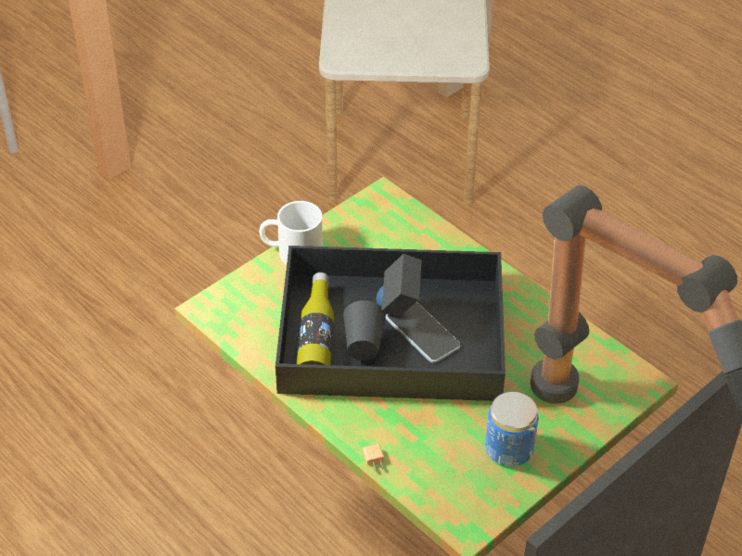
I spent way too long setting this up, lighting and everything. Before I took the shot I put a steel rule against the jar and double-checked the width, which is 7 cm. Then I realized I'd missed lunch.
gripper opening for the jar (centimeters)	7
